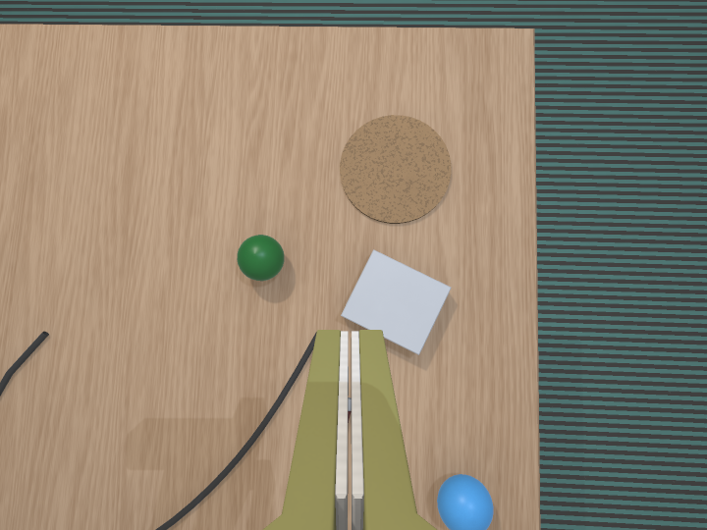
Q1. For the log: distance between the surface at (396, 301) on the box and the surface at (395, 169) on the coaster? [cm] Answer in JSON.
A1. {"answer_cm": 12.2}

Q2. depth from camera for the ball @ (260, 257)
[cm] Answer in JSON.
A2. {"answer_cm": 32.3}

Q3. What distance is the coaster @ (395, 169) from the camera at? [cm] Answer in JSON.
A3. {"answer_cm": 36.2}

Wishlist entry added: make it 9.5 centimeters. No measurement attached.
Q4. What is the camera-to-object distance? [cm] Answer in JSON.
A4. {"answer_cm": 36.2}

